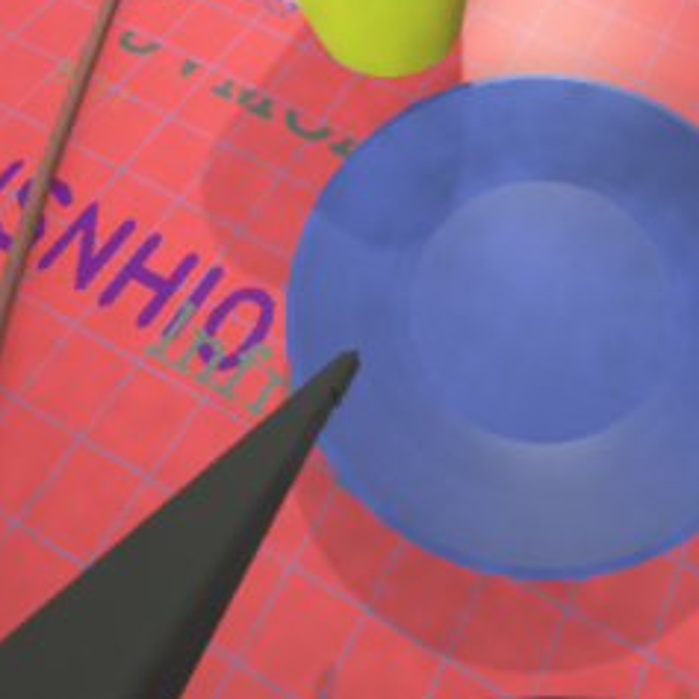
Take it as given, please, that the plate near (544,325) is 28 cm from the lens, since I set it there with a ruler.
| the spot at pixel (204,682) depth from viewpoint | 28.6 cm. |
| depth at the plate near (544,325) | 28 cm. |
